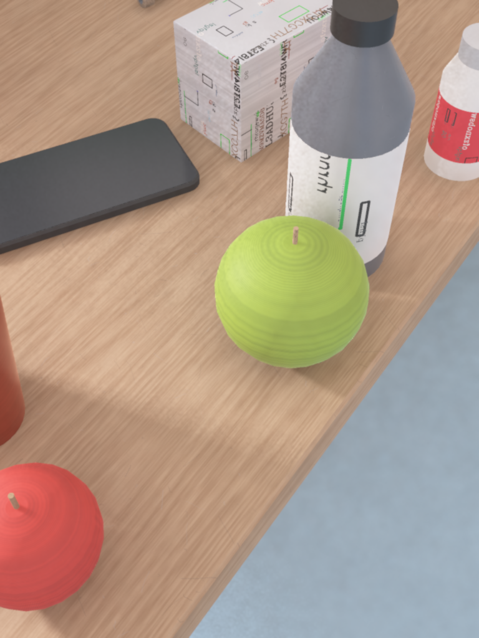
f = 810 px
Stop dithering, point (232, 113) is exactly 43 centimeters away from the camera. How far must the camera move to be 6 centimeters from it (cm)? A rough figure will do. 37 centimeters.
